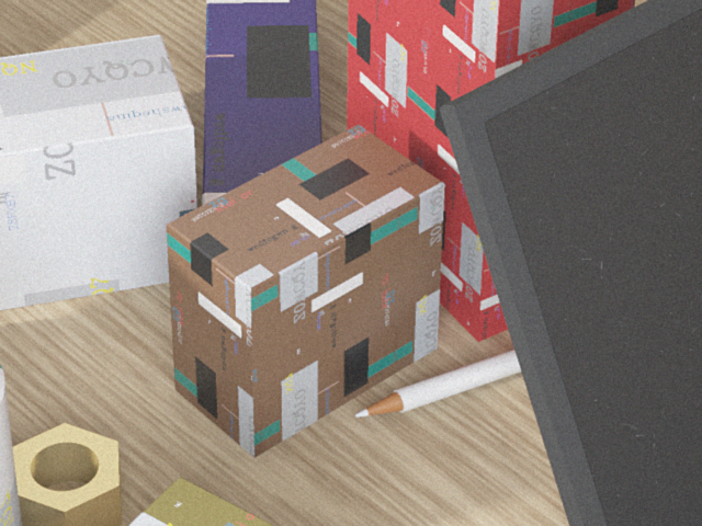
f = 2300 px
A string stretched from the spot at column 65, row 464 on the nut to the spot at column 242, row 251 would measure 10.5 cm.
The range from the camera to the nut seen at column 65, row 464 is 84.3 cm.
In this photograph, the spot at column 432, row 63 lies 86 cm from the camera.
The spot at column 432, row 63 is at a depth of 86 cm.
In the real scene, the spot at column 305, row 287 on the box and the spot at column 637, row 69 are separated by 15 cm, point to point.
